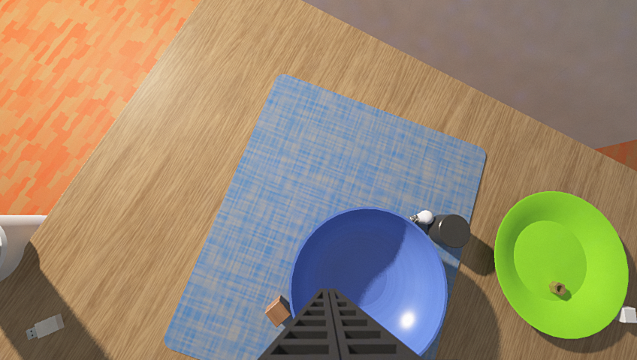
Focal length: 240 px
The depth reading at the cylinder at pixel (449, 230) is 325mm.
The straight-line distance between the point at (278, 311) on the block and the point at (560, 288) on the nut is 398mm.
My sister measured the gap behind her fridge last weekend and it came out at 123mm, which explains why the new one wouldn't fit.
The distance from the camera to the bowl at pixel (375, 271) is 337mm.
